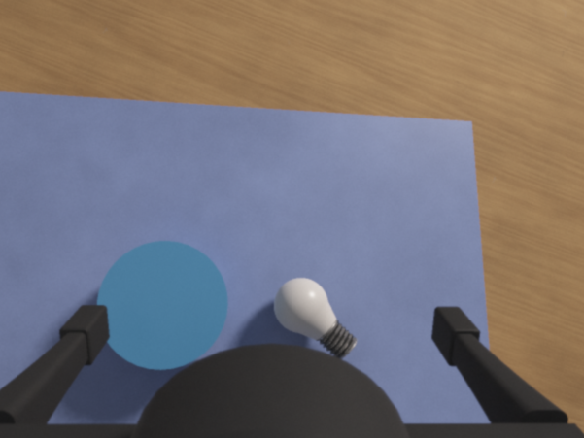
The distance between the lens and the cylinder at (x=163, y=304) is 8 in.
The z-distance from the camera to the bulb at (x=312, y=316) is 9 in.
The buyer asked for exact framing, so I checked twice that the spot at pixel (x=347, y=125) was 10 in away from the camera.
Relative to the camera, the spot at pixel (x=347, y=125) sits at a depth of 10 in.
